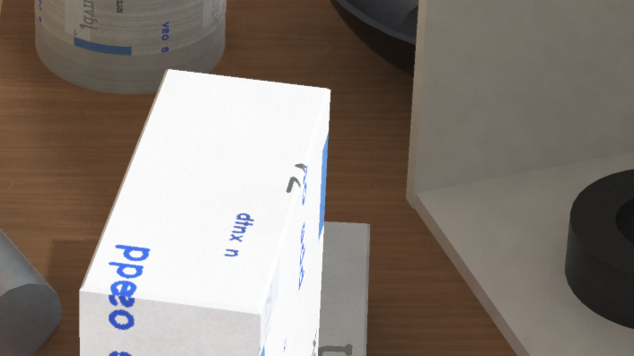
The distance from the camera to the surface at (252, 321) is 63.7 centimeters.
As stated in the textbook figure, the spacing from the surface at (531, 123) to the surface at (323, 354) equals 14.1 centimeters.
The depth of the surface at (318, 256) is 72.6 centimeters.
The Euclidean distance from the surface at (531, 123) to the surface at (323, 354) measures 14.1 centimeters.
